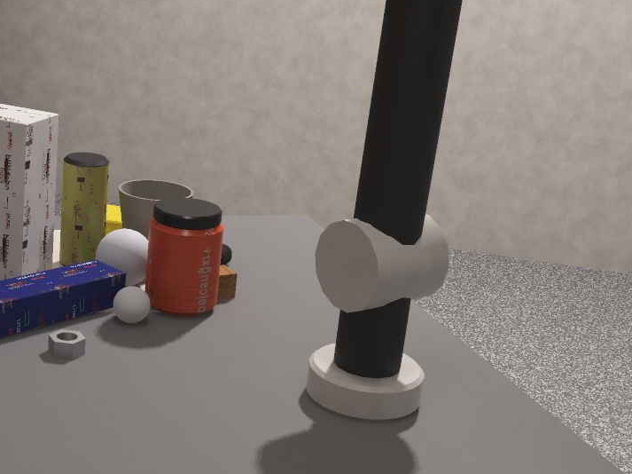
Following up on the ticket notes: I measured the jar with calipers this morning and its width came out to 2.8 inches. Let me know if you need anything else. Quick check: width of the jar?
Using the given value, 2.8 inches.

